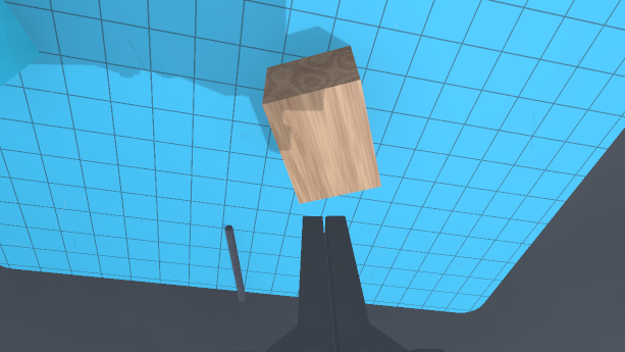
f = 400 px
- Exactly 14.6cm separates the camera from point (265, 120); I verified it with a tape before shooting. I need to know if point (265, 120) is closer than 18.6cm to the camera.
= yep
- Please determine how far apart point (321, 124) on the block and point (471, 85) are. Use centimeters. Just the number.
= 5.9
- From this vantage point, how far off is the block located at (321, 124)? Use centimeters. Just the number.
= 11.8
